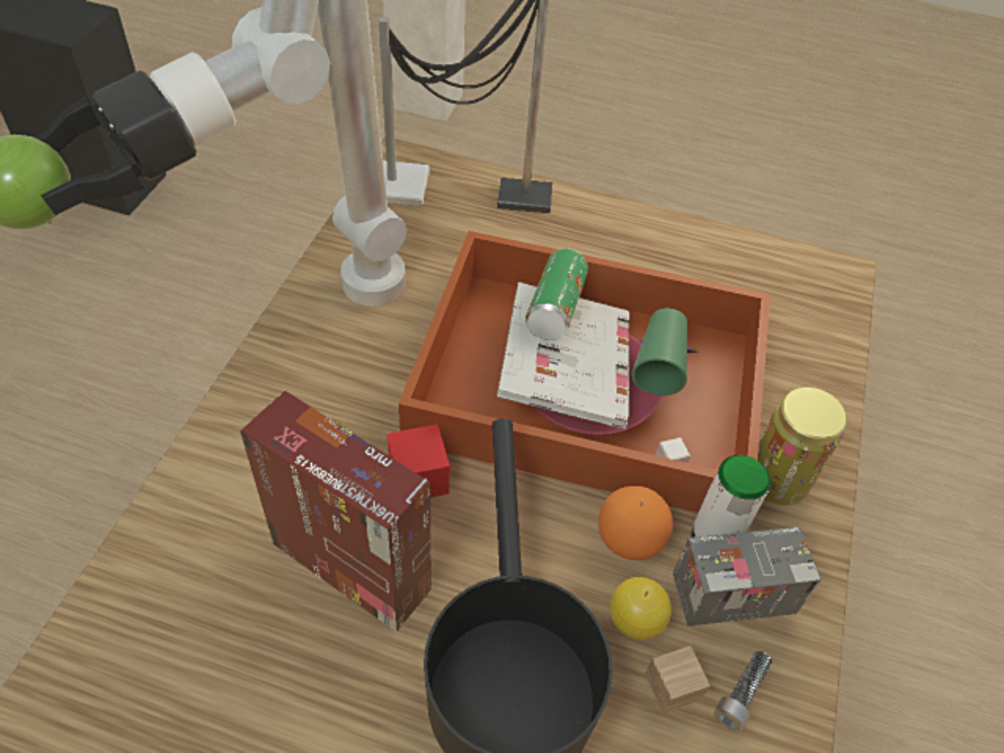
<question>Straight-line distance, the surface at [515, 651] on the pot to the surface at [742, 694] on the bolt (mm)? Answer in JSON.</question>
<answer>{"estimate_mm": 225}</answer>
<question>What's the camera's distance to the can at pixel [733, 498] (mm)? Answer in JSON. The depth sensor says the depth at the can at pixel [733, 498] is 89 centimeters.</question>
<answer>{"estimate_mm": 890}</answer>
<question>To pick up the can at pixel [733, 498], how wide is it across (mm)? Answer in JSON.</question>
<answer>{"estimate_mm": 50}</answer>
